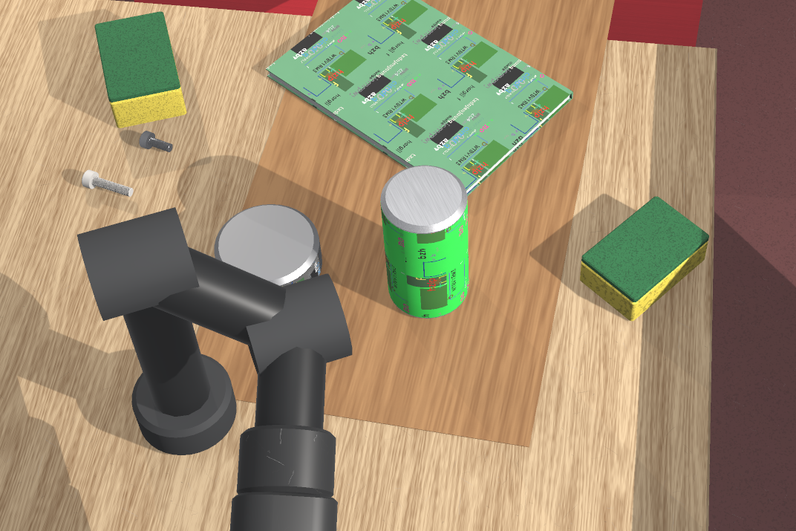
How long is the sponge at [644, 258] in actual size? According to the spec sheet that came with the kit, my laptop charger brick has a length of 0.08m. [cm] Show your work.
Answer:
Distance ~ 121.5 cm
Edges: (599, 295), (687, 219)
Span in the image = sqrt((687 - 599)**2 + (295 - 219)**2) = 116 px
Focal length ~ 1480 px
True span = distance * span in the image / focal length = 121.5 * 116 / 1480 = 9.5 cm
